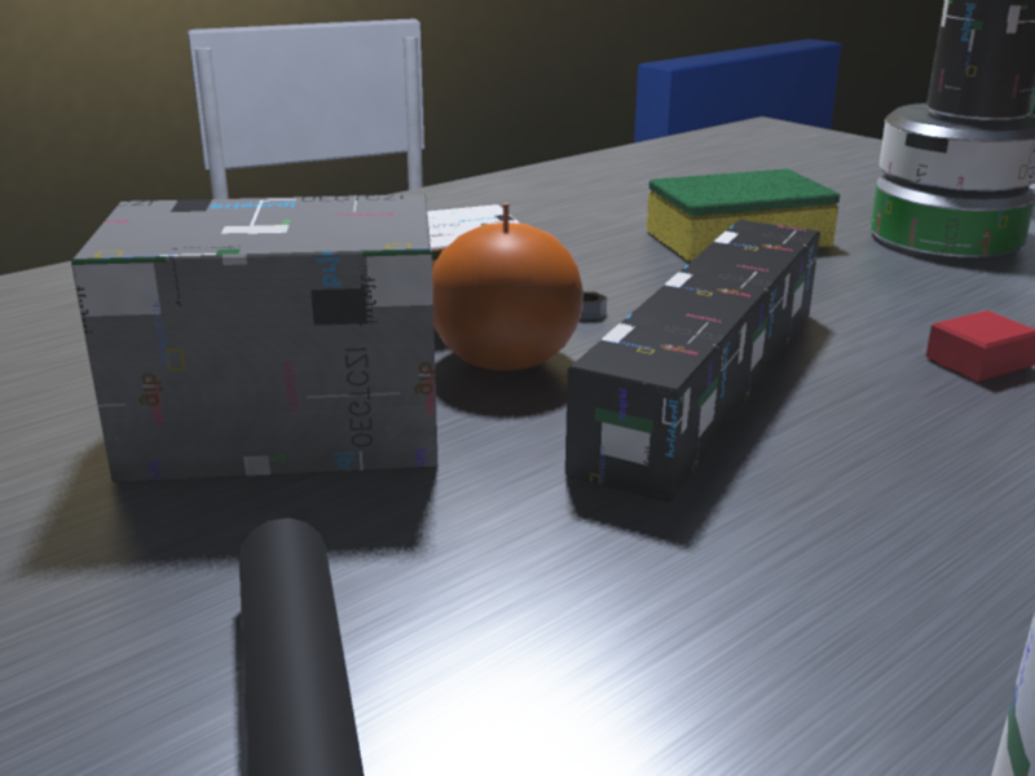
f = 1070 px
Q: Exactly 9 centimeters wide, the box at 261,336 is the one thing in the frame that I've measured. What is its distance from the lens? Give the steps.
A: True span = 9.0 cm (your figure)
Endpoints: (85, 343), (432, 327)
Span in the image = √((432 − 85)² + (343 − 327)²) = 347 px
Distance = focal length × true span / span in the image = 1070 × 9.0 / 347 = 27.8 cm
